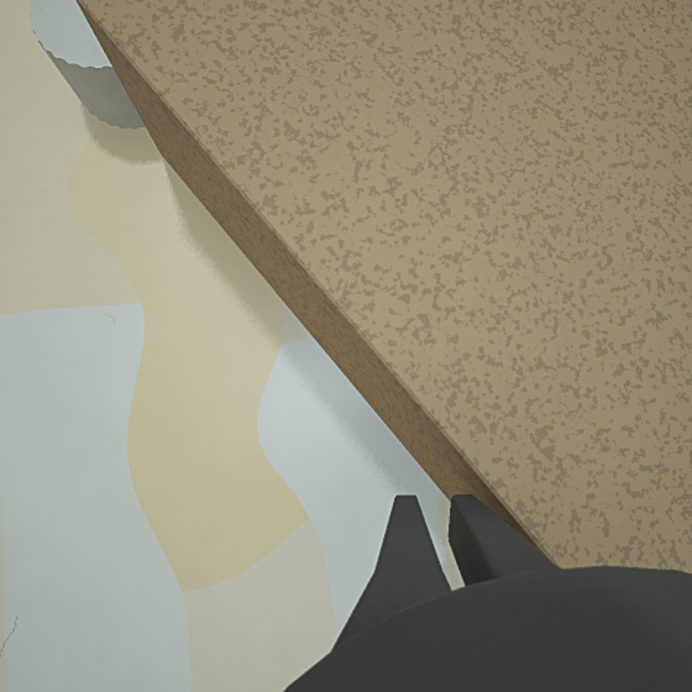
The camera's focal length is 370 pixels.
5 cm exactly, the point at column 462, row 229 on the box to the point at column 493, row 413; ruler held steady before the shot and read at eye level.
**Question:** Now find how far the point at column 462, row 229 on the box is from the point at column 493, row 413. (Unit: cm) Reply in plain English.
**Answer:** From the point at column 462, row 229 on the box to the point at column 493, row 413 it is 5 cm.

